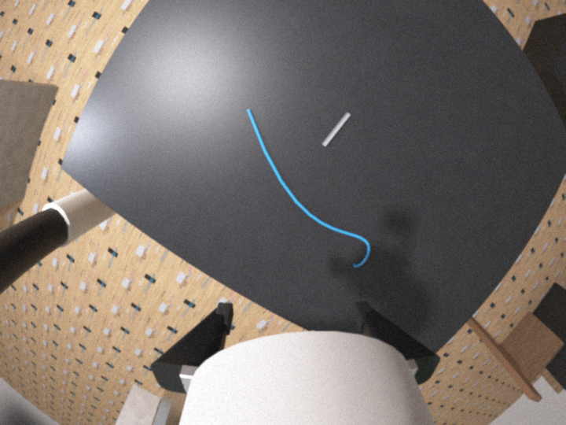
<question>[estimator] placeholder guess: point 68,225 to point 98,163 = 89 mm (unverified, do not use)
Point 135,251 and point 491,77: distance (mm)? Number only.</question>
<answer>1536</answer>
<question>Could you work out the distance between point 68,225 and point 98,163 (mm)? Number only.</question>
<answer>137</answer>
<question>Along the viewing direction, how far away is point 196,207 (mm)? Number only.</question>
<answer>415</answer>
